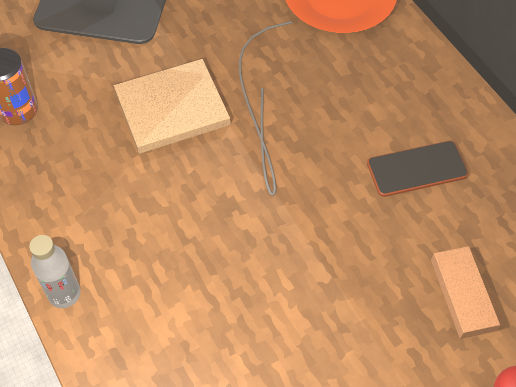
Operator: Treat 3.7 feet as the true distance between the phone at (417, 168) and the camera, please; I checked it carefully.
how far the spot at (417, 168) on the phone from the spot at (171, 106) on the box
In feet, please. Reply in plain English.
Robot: Straight line: 1.2 feet.
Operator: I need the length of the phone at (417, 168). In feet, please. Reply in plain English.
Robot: It's 0.4 feet long.
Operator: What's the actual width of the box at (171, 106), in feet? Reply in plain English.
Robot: 0.5 feet wide.
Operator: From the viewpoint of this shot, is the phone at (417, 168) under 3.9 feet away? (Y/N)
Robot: Y.
